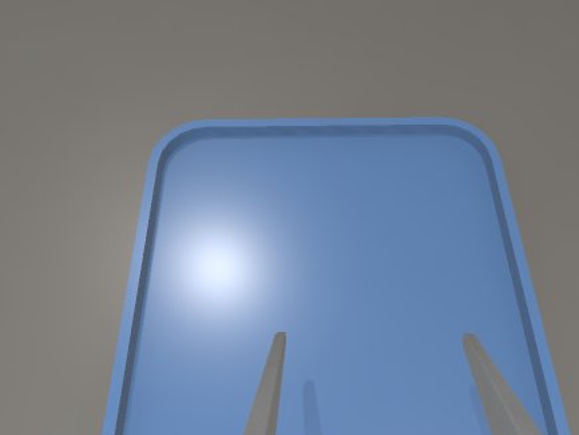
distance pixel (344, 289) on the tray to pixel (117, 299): 10 cm.
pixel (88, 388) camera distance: 18 cm.
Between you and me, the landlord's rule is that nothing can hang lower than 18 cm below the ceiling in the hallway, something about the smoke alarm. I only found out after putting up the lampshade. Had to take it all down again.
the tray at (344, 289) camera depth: 19 cm.
